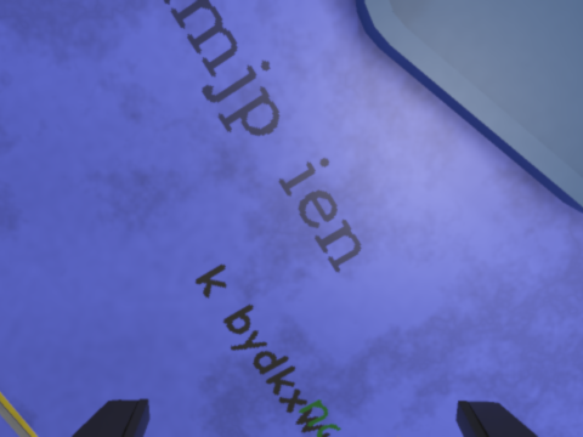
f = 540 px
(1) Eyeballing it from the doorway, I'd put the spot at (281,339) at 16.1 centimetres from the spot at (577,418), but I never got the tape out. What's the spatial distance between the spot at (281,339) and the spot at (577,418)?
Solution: 12.9 centimetres
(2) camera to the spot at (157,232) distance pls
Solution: It's about 20.5 centimetres away.
